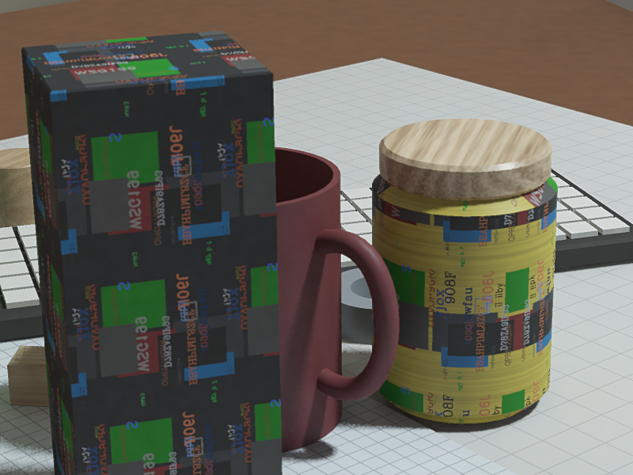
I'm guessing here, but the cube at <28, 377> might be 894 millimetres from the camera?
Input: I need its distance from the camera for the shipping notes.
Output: Along the camera's viewing axis, the cube at <28, 377> is 714 millimetres out.
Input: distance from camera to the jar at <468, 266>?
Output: Along the camera's viewing axis, the jar at <468, 266> is 667 millimetres out.
